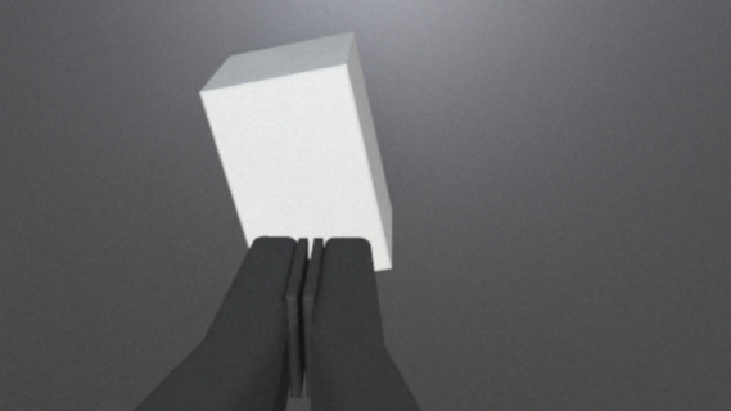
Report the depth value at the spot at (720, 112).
0.222 metres
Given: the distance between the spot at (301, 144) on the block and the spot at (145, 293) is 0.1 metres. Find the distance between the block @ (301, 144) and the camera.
0.179 metres
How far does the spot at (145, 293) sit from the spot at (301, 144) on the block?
0.1 metres
